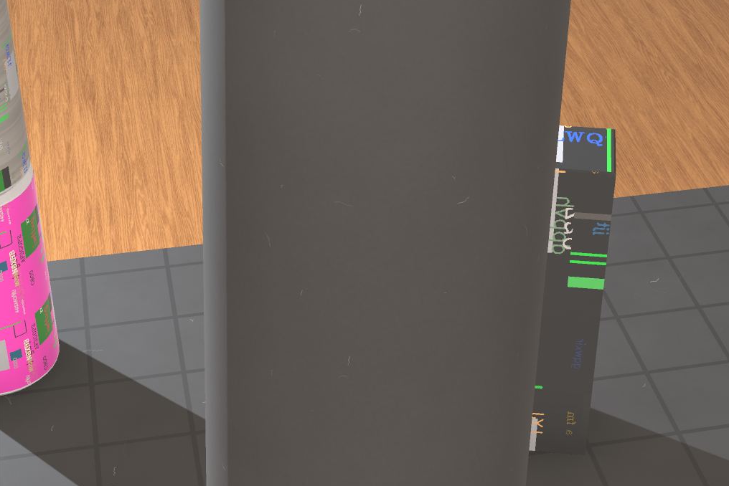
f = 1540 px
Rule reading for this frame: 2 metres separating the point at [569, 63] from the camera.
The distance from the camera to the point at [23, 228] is 0.573 metres.
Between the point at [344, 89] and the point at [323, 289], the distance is 0.029 metres.
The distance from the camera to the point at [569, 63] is 2 metres.
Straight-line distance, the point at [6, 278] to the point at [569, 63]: 1.499 metres.
